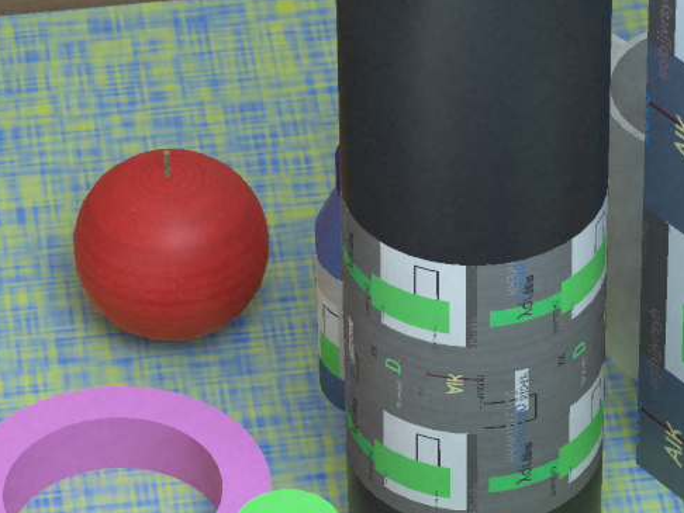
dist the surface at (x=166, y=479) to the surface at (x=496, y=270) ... 0.2 m.
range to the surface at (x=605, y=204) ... 1.66 m.
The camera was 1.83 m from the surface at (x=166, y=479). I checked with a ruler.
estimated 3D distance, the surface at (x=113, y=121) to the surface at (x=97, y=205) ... 0.14 m.
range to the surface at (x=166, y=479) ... 1.83 m.
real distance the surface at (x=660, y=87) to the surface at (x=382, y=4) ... 0.13 m.
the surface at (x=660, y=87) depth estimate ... 1.71 m.
